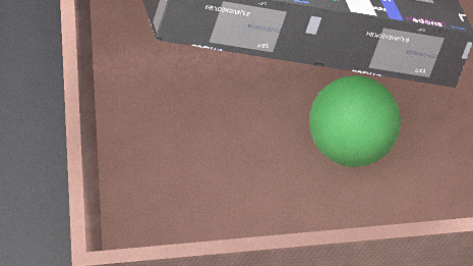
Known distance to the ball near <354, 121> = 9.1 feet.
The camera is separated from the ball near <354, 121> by 9.1 feet.
